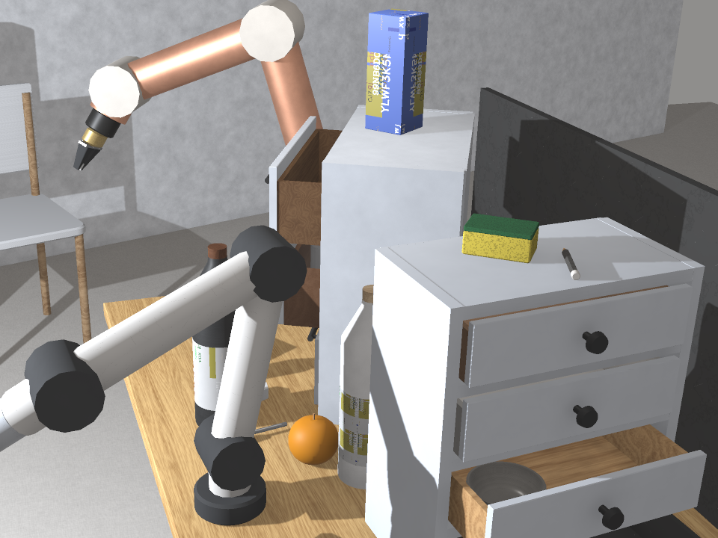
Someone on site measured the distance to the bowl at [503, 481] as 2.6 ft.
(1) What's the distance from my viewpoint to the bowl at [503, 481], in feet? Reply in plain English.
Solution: 2.6 ft from the camera.
